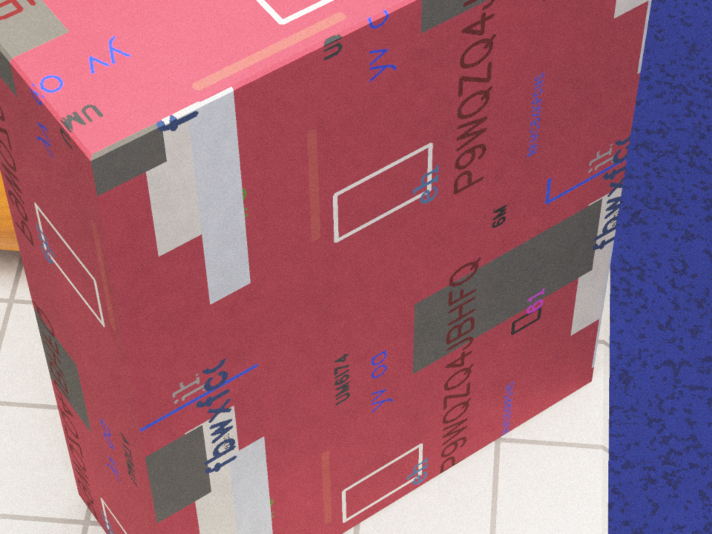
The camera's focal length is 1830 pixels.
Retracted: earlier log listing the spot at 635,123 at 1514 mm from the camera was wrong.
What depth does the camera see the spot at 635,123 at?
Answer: It's about 1923 mm away.
